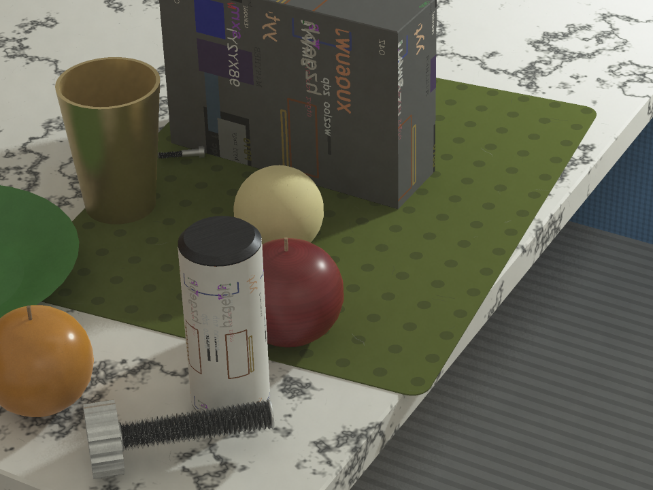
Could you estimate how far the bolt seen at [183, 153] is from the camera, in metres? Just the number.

1.471

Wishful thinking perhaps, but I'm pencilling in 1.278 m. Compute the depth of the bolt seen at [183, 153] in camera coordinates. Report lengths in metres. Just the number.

1.471

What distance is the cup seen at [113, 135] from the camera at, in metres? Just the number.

1.345

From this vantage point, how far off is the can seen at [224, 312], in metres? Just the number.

1.149

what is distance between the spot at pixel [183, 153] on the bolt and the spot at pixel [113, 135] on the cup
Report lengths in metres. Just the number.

0.134

